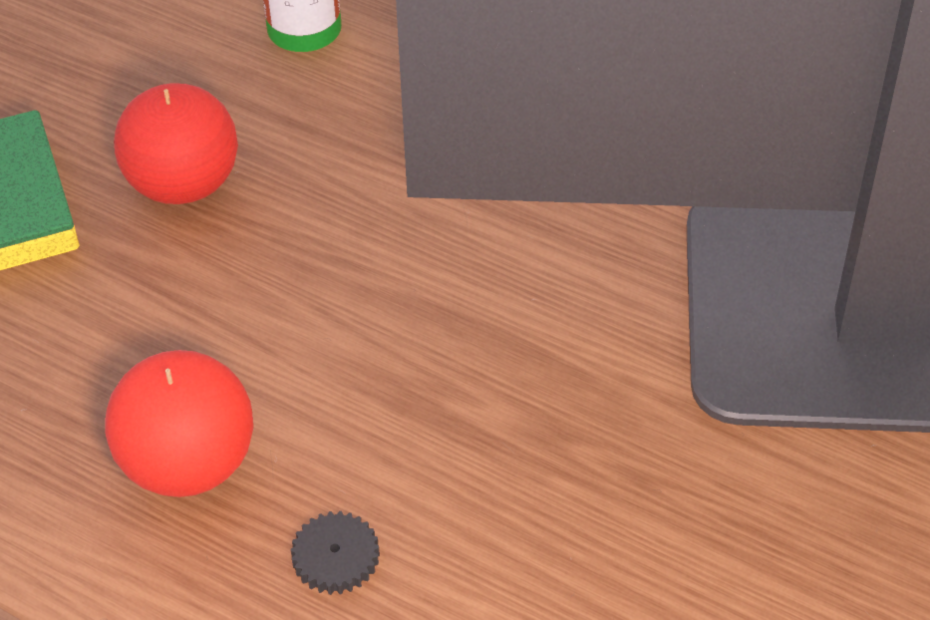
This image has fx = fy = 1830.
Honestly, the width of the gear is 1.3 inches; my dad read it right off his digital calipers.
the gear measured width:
1.3 inches
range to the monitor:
26.6 inches
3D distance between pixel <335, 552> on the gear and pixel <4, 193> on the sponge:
9.1 inches
